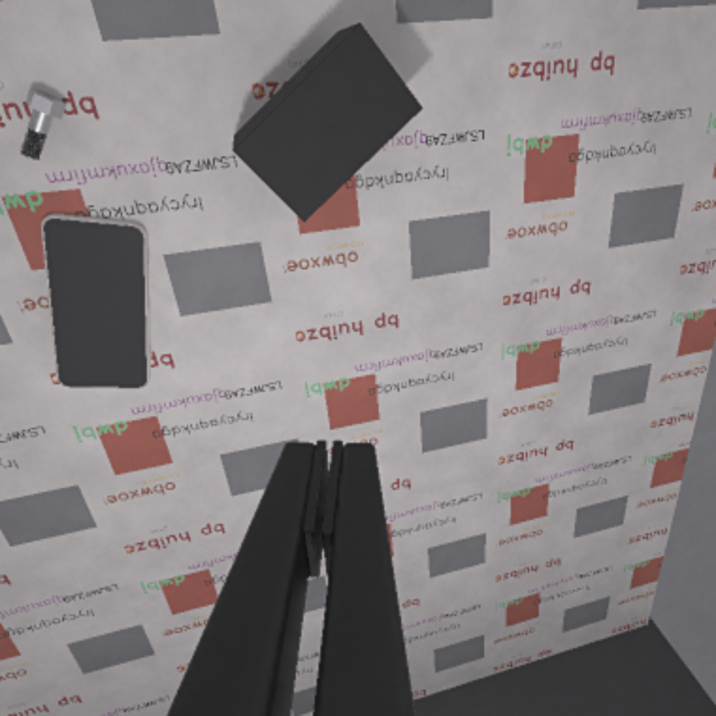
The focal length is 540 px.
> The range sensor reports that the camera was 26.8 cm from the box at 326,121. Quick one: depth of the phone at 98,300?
35.7 cm
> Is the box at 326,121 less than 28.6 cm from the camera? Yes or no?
yes
